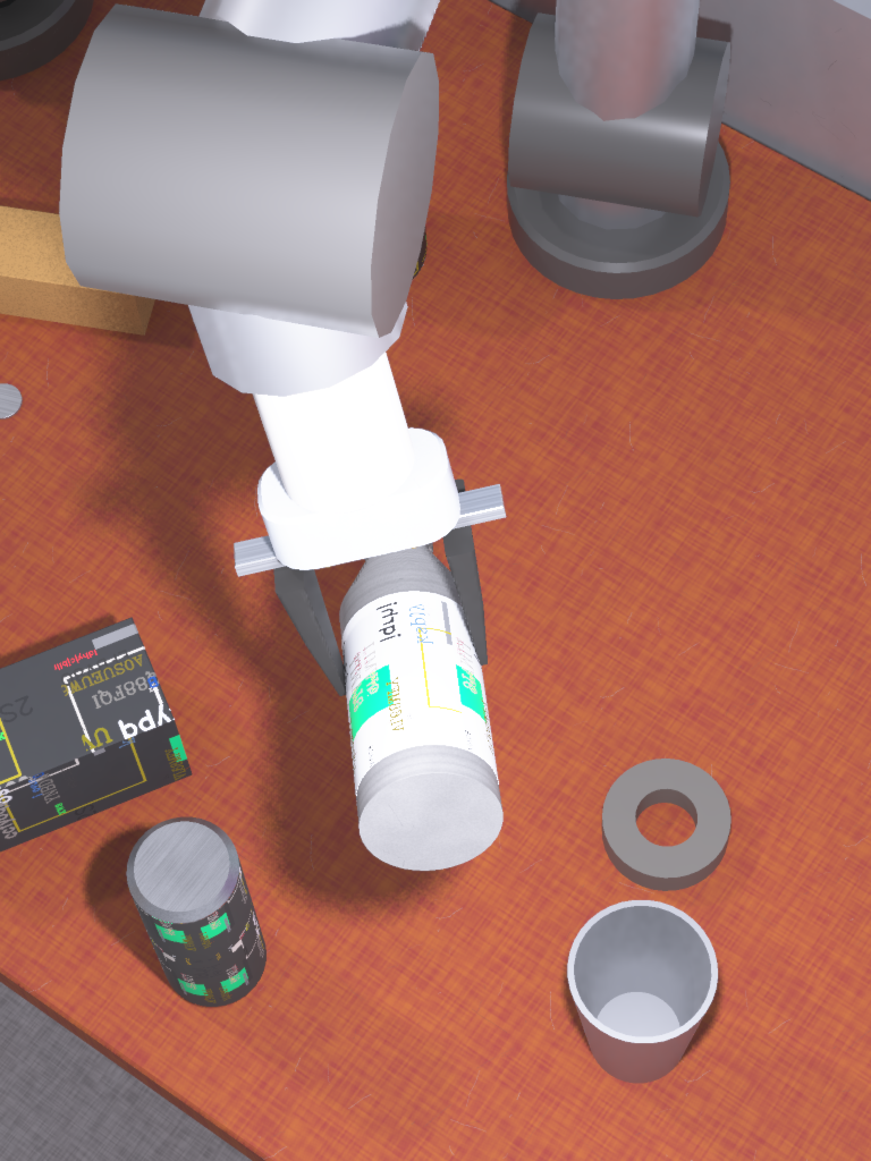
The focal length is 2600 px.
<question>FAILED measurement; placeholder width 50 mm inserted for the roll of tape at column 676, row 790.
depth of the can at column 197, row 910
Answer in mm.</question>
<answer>1205</answer>
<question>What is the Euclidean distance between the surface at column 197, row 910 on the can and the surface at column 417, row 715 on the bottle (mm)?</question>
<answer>248</answer>
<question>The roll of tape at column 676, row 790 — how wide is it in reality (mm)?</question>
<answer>65</answer>
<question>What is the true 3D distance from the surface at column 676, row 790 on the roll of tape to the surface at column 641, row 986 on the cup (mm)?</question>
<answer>105</answer>
